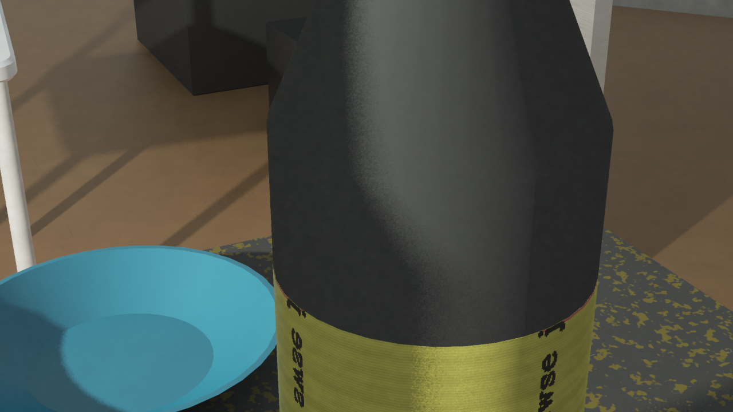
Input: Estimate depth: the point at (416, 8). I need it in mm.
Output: 199
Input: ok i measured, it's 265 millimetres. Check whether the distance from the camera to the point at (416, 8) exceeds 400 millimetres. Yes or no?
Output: No.
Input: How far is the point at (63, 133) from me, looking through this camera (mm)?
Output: 3250
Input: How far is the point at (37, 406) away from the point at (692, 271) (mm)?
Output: 2099
